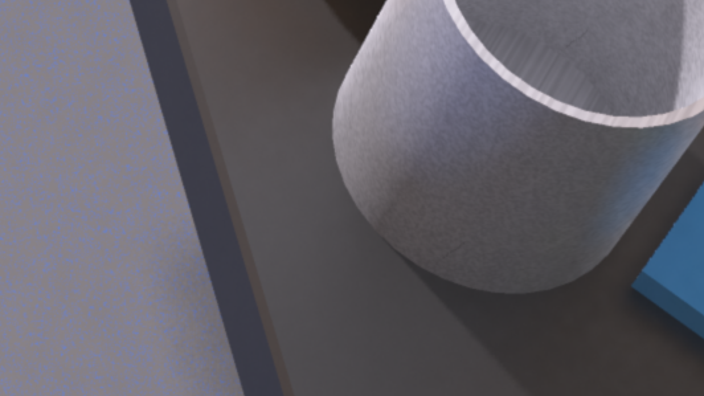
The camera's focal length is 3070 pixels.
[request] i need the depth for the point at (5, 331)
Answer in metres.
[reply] approximately 1.688 m
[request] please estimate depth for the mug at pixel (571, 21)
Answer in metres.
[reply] approximately 0.86 m
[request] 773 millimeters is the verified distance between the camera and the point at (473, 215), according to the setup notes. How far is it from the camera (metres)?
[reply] 0.773 m
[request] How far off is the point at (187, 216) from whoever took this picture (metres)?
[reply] approximately 1.701 m
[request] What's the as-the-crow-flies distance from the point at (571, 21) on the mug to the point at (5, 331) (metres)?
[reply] approximately 0.844 m
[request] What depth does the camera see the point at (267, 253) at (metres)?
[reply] approximately 0.786 m
